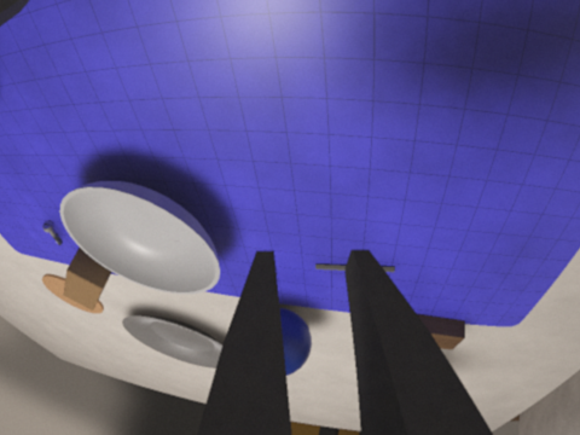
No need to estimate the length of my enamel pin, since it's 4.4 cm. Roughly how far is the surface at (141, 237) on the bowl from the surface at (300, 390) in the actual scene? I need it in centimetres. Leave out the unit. 39.6
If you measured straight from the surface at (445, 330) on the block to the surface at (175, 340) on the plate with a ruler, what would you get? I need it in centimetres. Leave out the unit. 34
